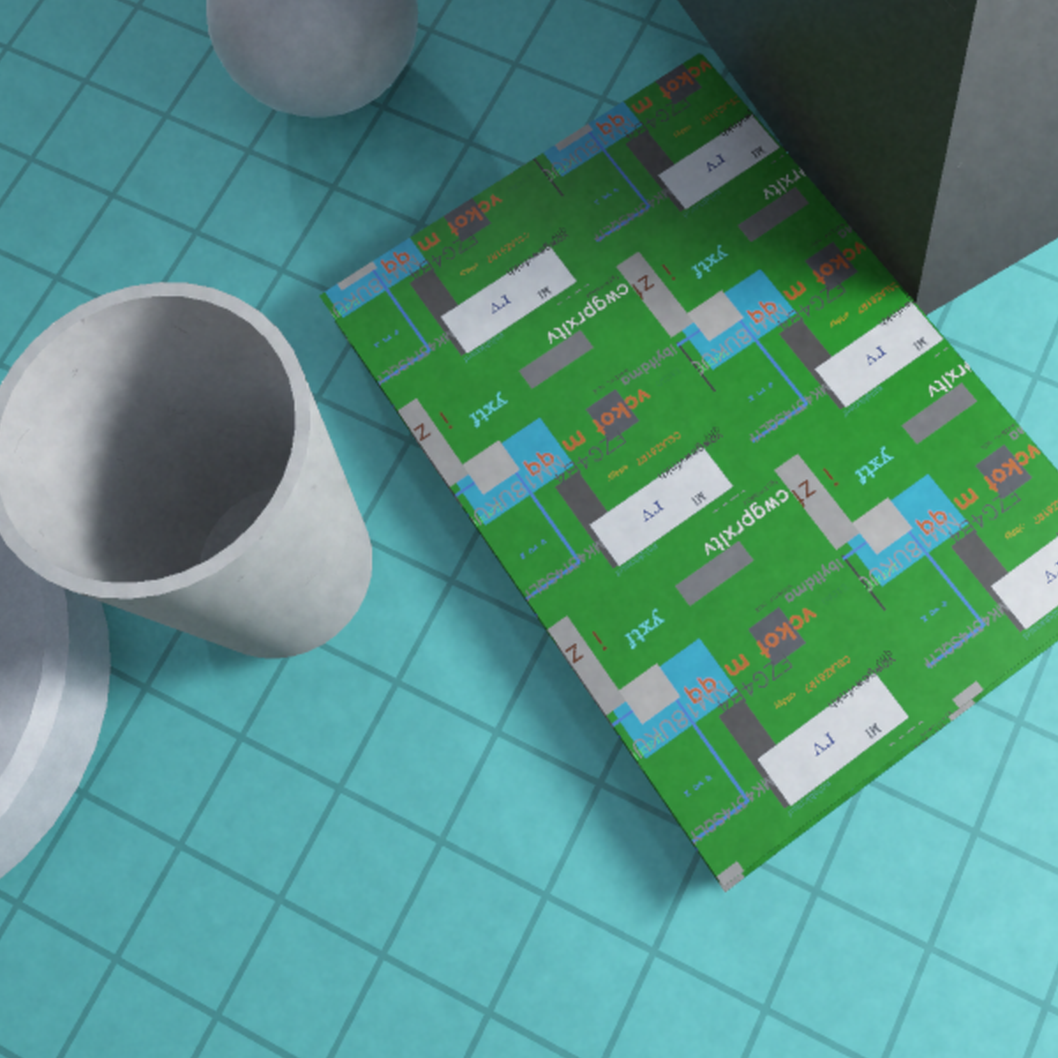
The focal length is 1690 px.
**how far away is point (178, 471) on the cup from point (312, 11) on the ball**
About 5 inches

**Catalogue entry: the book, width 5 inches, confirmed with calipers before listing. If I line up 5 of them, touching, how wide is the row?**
25 inches

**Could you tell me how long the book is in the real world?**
About 7 inches

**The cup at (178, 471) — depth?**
About 17 inches

